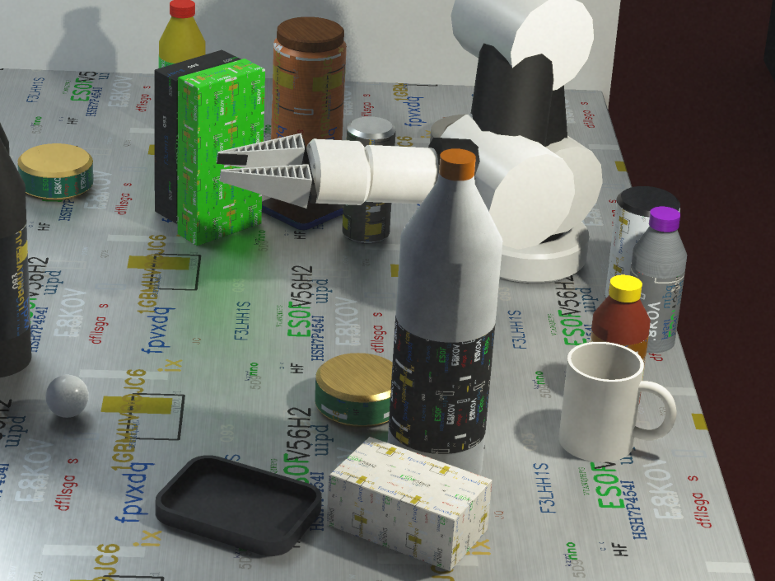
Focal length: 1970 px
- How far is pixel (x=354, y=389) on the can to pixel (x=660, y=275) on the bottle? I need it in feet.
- Around 1.1 ft.
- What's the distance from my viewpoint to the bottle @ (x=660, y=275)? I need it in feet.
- The camera is 6.4 ft from the bottle @ (x=660, y=275).
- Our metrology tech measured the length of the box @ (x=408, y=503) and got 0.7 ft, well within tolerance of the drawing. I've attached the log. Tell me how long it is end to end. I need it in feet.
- That's given as 0.7 ft.
